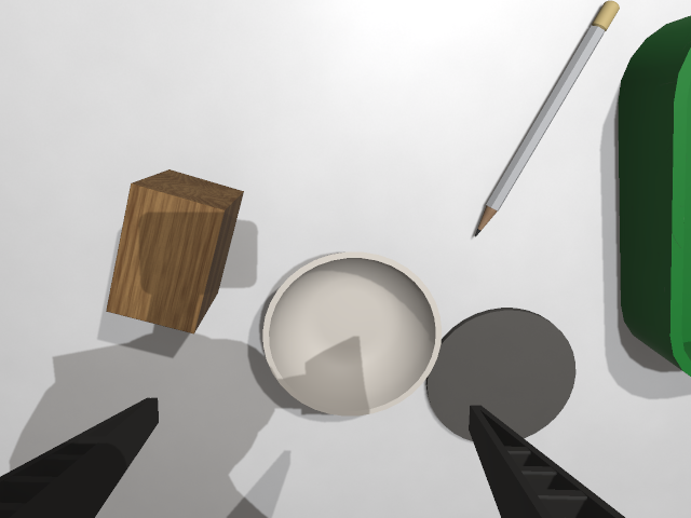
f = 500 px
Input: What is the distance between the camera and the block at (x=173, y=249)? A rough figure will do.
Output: Along the camera's viewing axis, the block at (x=173, y=249) is 21 centimeters out.
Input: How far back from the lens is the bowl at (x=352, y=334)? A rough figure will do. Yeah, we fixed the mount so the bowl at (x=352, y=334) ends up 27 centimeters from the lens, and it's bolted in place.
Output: In camera coordinates, the bowl at (x=352, y=334) has a depth of 27 centimeters.
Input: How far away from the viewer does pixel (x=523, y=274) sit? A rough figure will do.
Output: Along the camera's viewing axis, pixel (x=523, y=274) is 27 centimeters out.
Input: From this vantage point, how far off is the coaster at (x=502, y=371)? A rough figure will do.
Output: The range from the camera to the coaster at (x=502, y=371) is 28 centimeters.
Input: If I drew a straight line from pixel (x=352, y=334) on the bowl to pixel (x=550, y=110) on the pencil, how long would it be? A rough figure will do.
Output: Measured point to point, pixel (x=352, y=334) on the bowl and pixel (x=550, y=110) on the pencil are 15 centimeters apart.
